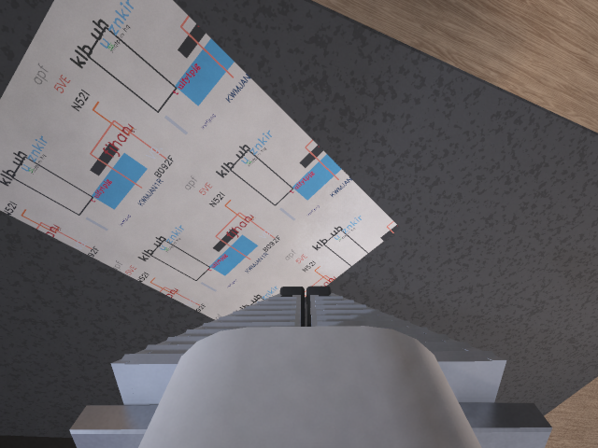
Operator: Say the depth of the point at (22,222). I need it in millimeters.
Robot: 255 millimeters.
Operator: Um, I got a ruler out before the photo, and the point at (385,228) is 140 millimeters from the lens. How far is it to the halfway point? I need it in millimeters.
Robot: 70 millimeters.
